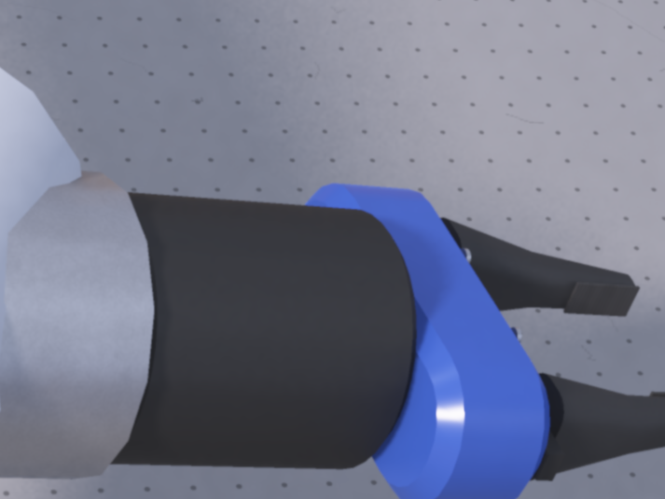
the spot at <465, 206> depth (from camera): 1.009 m
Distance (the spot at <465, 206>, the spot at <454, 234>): 0.213 m
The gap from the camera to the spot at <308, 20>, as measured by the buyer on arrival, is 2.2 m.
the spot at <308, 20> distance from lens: 2.2 m
